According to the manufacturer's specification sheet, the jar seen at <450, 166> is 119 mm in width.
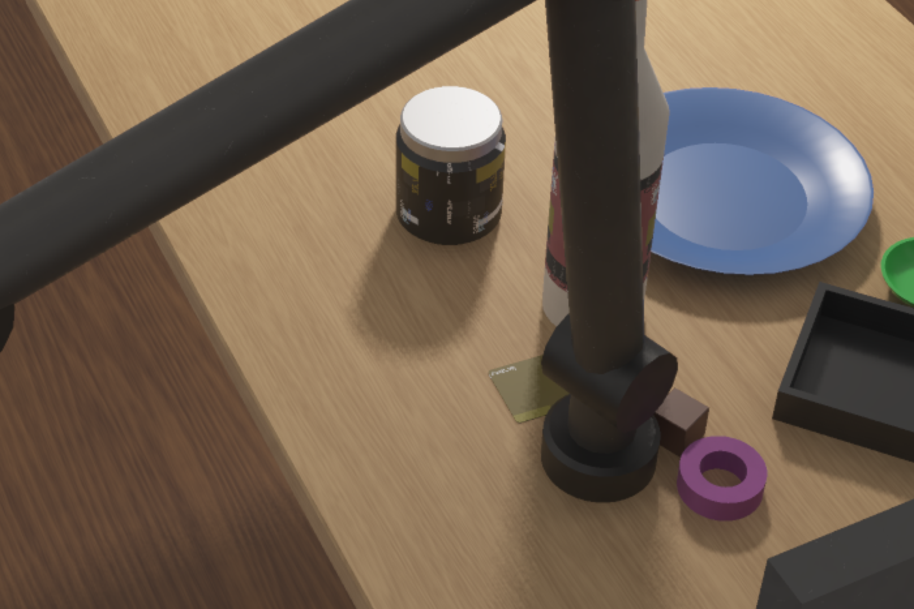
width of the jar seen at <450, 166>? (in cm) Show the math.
Actual size ~ 11.9 cm (given)
There's nothing to calculate: the width is 11.9 cm.
